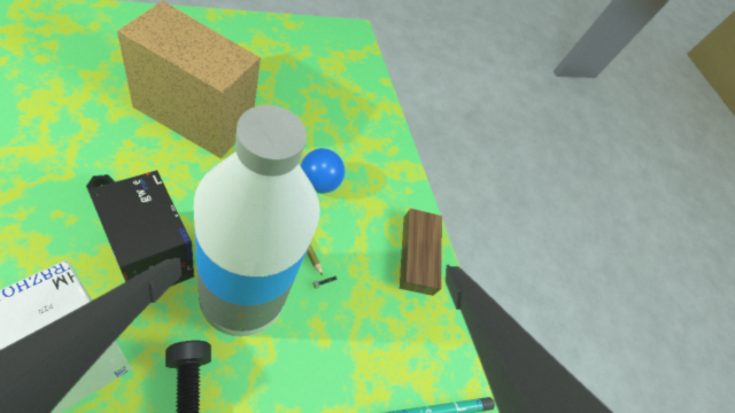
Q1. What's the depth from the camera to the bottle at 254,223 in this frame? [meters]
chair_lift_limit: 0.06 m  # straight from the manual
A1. 0.222

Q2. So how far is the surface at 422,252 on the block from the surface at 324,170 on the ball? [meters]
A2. 0.117

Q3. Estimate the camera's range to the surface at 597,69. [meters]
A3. 1.853

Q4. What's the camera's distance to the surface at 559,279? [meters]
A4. 1.318

